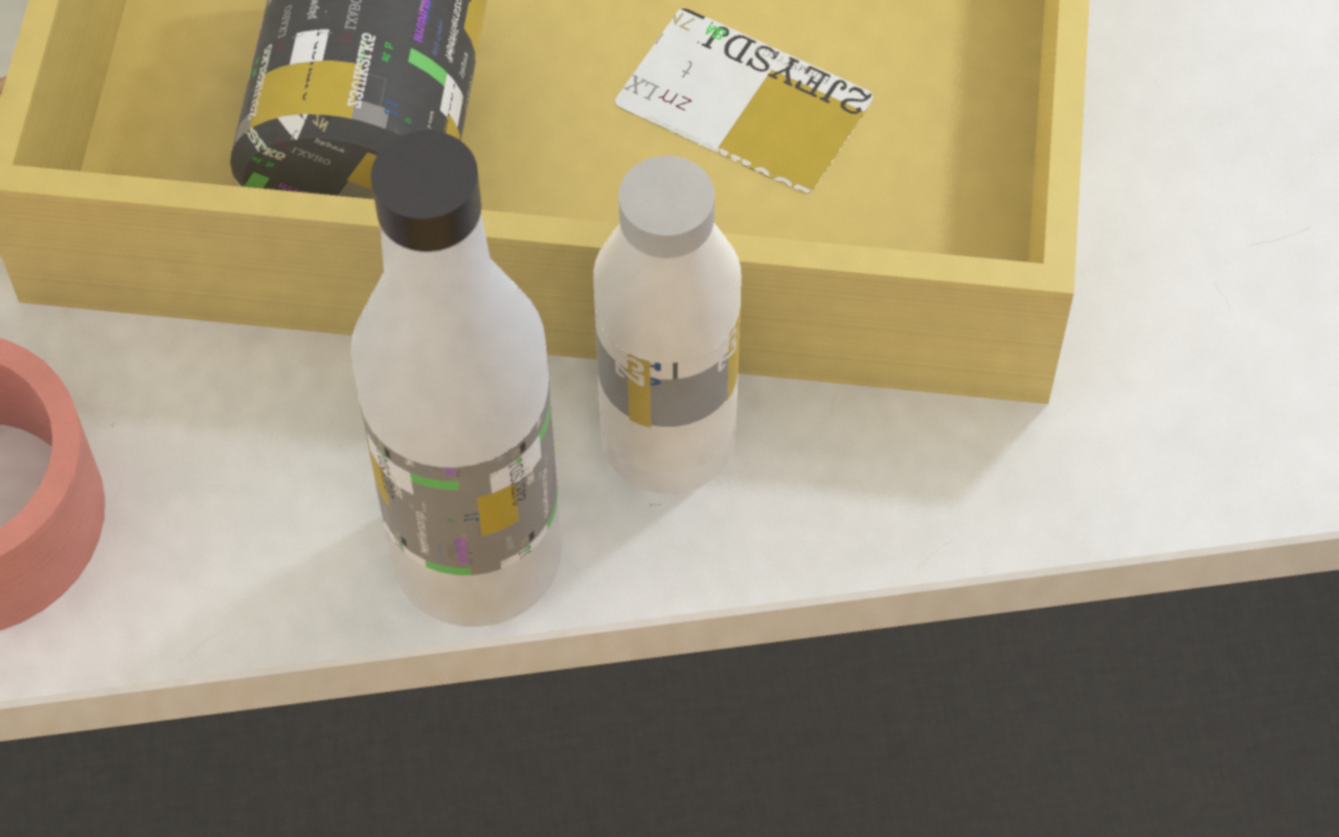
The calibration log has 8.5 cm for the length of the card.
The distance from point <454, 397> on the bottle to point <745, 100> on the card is 27.7 cm.
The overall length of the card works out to 8.5 cm.
